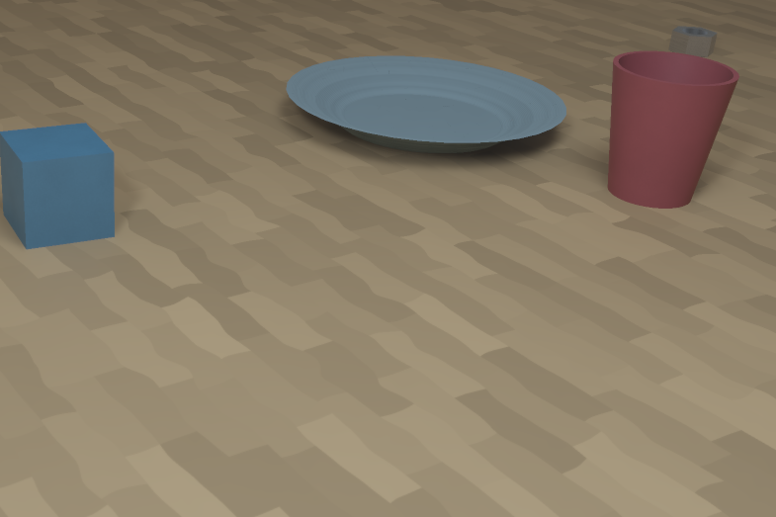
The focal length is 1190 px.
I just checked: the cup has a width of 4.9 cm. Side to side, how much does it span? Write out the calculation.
Physical span ≈ 4.9 cm (as stated)
So the width is 4.9 cm.
